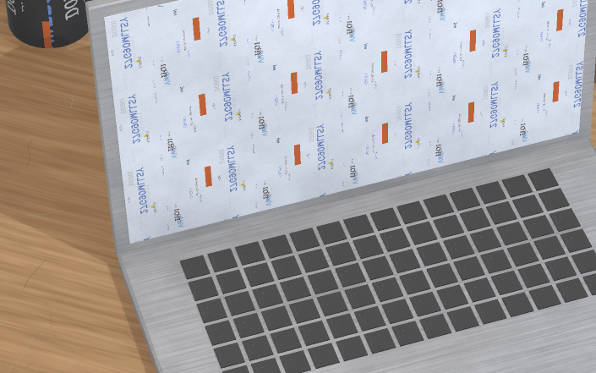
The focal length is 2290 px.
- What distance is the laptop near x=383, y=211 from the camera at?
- ~153 centimeters
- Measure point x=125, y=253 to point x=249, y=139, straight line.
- ~12 centimeters
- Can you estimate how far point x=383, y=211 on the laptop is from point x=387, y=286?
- ~6 centimeters
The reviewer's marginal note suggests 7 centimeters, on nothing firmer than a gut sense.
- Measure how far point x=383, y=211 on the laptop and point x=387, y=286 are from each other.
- ~6 centimeters
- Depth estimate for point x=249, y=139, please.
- ~148 centimeters
